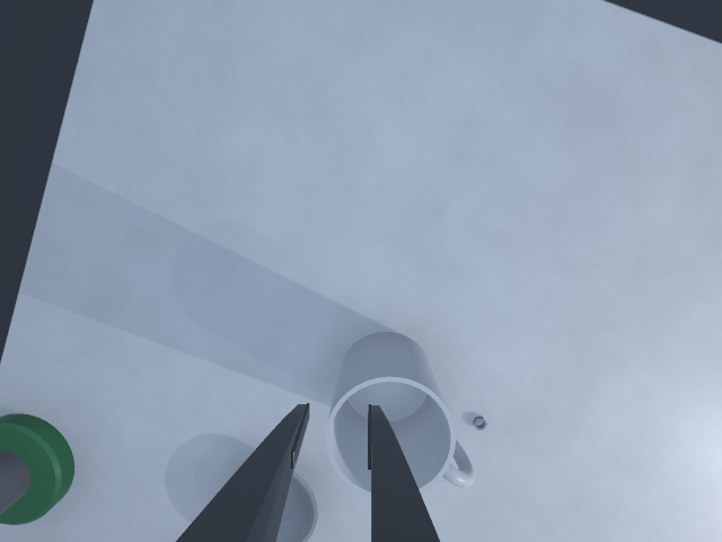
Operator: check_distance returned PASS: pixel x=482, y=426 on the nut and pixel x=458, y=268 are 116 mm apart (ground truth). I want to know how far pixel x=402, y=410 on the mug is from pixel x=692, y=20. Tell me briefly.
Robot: 1032 mm
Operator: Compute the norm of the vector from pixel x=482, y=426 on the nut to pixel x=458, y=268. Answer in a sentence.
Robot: The stated value is 116 mm.
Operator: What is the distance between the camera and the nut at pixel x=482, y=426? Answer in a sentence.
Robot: The depth is 338 mm.
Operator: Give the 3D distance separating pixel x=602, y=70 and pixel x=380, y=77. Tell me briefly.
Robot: Straight line: 146 mm.
